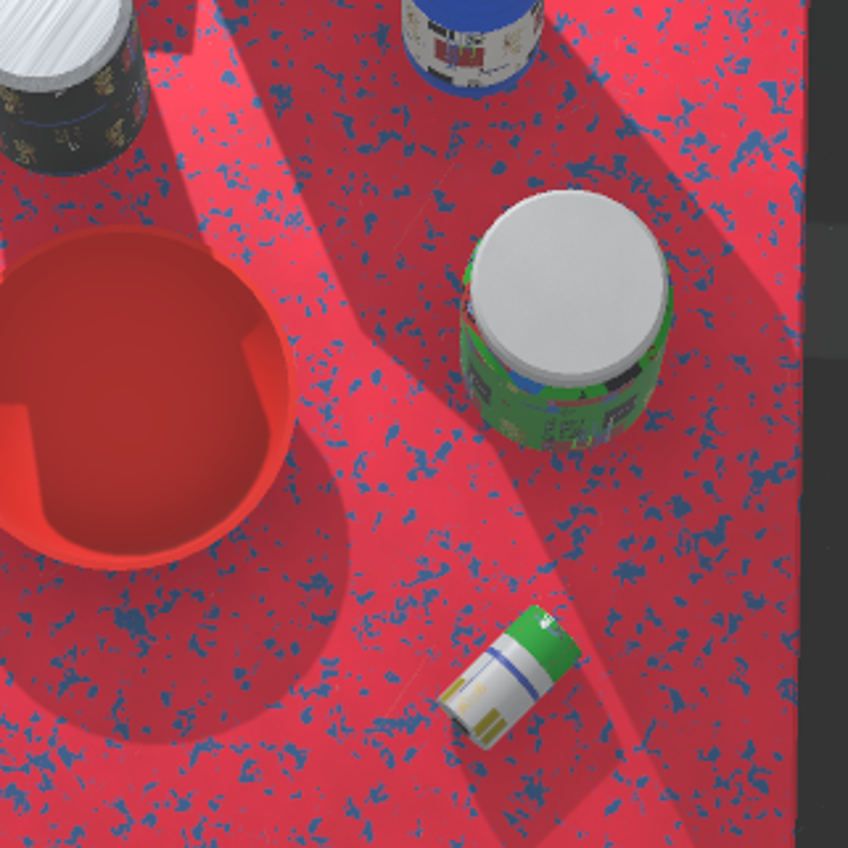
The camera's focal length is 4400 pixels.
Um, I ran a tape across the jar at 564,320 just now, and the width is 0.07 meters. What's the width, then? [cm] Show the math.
Physical size = 7.0 cm (as stated)
No estimate is needed, so the answer is 7.0 cm.
